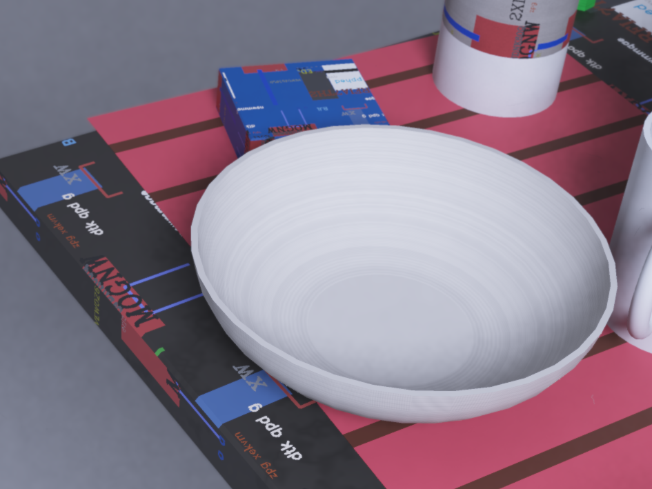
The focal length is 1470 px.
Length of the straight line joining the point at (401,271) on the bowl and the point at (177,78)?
178.7 centimeters
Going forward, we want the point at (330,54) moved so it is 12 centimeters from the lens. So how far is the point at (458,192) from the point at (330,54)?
Somewhere around 186.3 centimeters.
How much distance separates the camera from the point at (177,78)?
Approximately 246.9 centimeters.
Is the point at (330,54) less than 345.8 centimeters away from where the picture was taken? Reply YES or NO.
YES
